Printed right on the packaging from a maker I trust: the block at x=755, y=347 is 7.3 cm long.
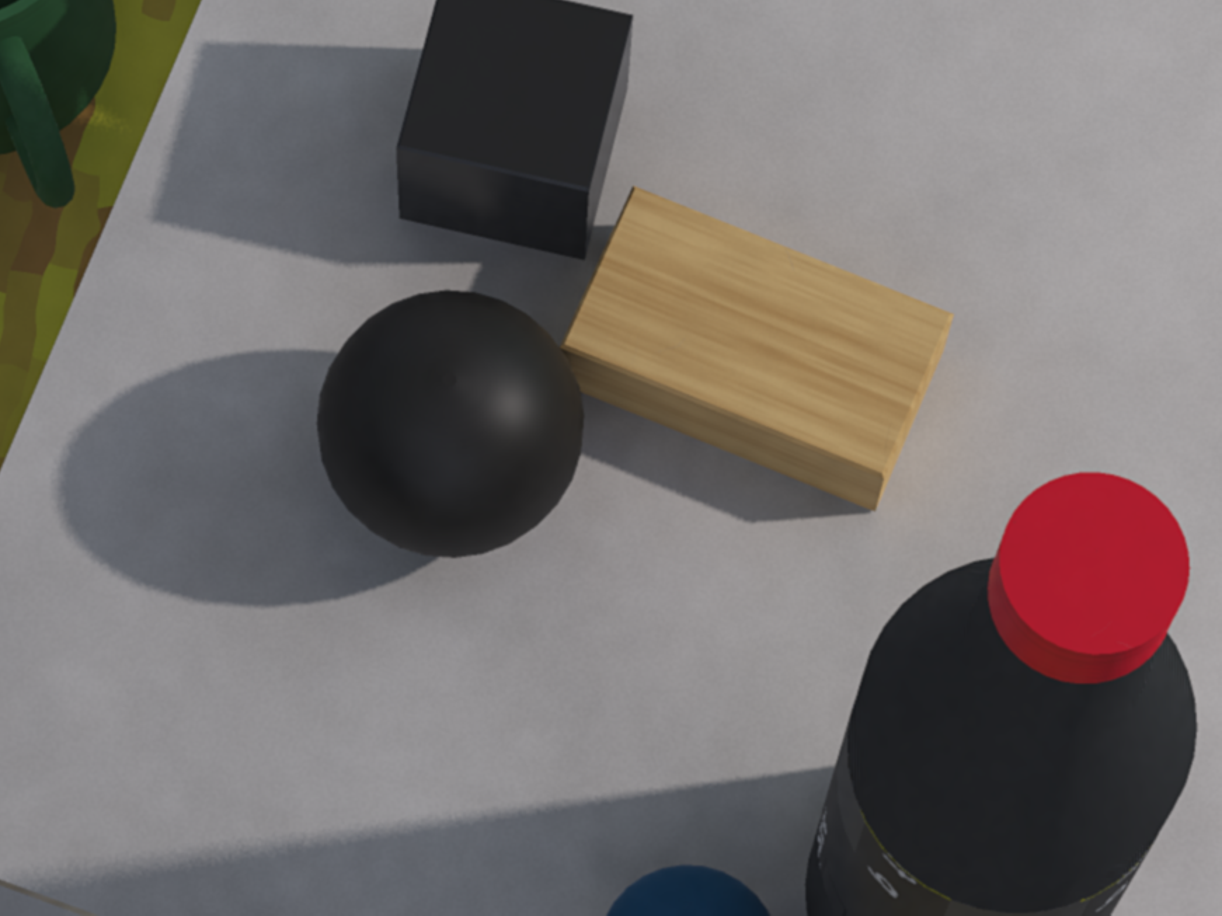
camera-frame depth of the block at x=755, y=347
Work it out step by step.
True size ≈ 7.3 cm (your figure)
Edges: (589, 280), (916, 413)
Apparent size = √((916 − 589)² + (413 − 280)²) = 353 px
Focal length ≈ 4560 px
Distance = focal length × true size ÷ apparent size = 4560 × 7.3 ÷ 353 = 94.3 cm
